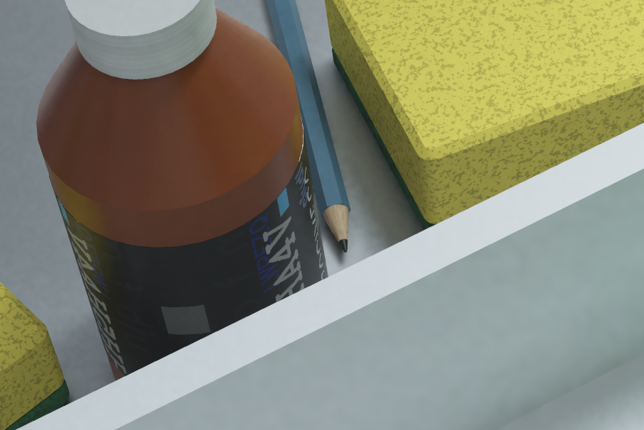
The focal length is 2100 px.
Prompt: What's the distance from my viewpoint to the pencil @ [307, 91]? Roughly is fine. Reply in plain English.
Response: About 57 centimetres from the camera.

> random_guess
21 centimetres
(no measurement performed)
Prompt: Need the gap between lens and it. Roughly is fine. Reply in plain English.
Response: Somewhere near 57 centimetres.

